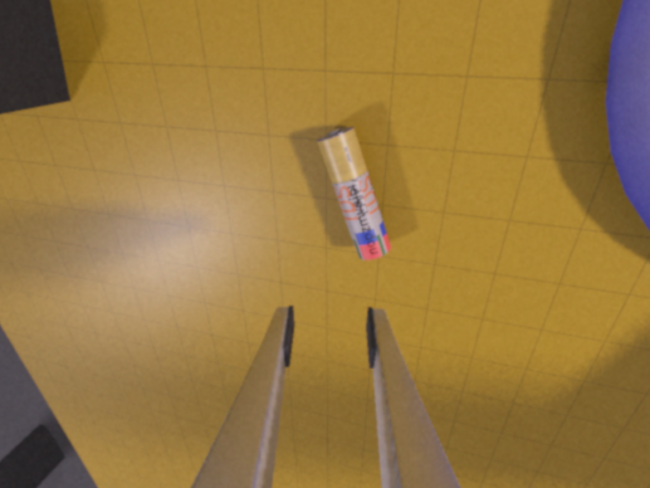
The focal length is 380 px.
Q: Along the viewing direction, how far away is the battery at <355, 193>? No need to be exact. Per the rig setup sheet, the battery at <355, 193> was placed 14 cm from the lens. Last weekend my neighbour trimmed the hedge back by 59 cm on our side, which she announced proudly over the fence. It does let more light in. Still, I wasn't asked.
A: 14 cm
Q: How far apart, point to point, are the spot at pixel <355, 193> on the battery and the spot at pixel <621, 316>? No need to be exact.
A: 11 cm
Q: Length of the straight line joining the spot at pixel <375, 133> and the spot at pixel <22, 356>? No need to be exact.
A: 34 cm
